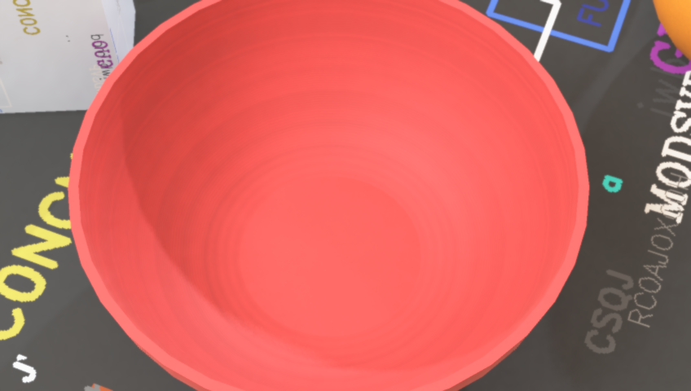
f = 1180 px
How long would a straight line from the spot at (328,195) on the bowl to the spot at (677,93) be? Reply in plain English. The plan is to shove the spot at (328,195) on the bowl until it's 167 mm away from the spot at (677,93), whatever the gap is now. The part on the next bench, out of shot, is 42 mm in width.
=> Straight-line distance, the spot at (328,195) on the bowl to the spot at (677,93): 136 mm.
